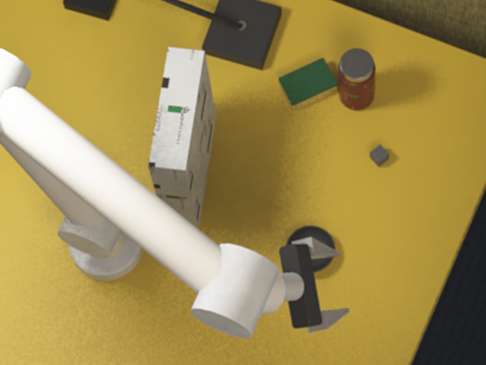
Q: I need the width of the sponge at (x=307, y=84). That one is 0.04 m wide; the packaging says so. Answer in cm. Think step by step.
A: Real size ≈ 4.0 cm (given)
So the width is 4.0 cm.
